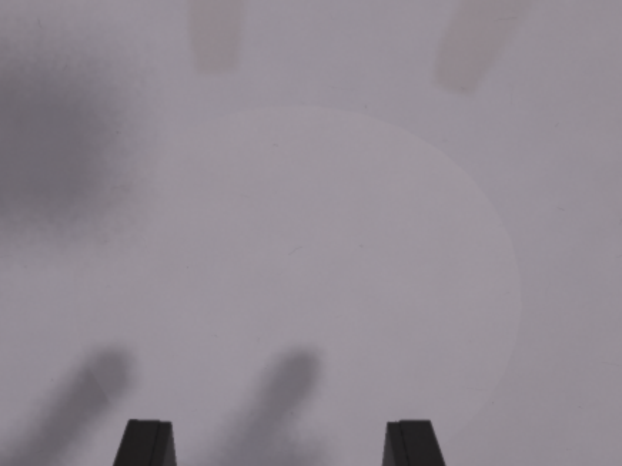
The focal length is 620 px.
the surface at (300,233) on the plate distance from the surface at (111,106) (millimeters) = 50
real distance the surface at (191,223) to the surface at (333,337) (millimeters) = 46
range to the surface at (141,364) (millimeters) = 159
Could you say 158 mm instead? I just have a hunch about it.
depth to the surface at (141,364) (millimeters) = 159
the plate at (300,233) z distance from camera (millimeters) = 145
